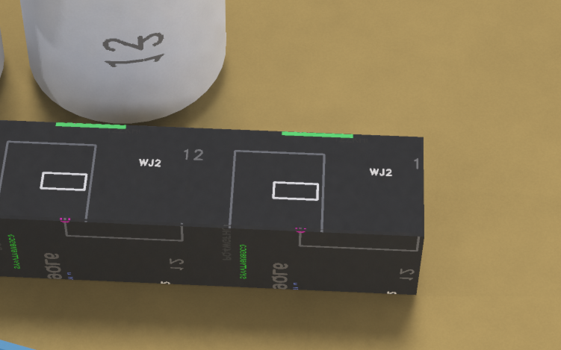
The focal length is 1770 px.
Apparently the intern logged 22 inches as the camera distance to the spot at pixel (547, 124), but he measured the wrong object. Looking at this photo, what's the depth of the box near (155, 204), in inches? 23.9 inches
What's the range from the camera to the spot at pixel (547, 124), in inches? 26.8 inches
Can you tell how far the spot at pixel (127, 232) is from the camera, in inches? 23.9 inches
